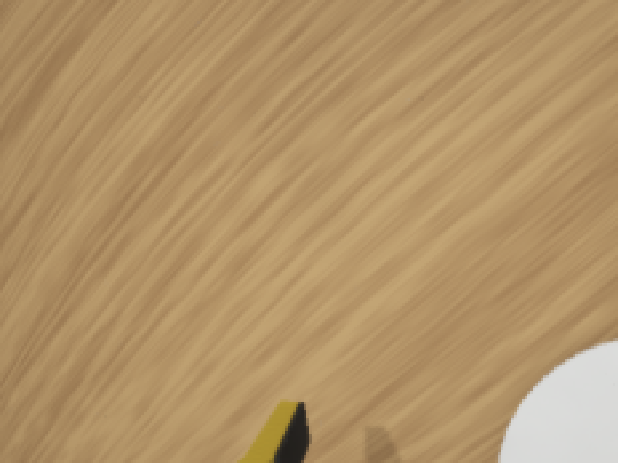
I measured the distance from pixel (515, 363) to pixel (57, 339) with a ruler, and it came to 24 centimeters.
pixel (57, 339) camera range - 29.6 centimeters
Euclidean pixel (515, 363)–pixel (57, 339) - 24 centimeters
